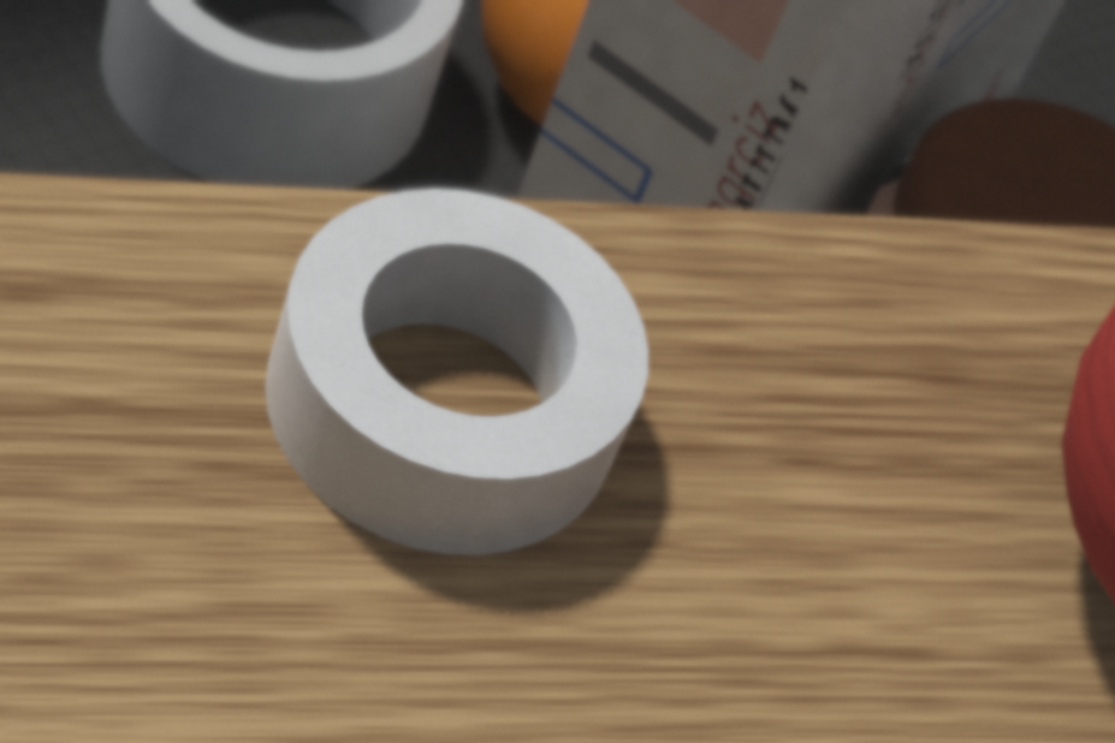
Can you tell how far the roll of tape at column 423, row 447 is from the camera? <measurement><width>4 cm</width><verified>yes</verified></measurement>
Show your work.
Actual size ≈ 4.0 cm, as given
Edge pixels: (282, 315), (625, 429)
Size in pixels = sqrt((625 - 282)^2 + (429 - 315)^2) = 361 px
Focal length ≈ 2750 px
Distance from the camera = focal length * actual size / size in pixels = 2750 * 4.0 / 361 = 30.5 cm
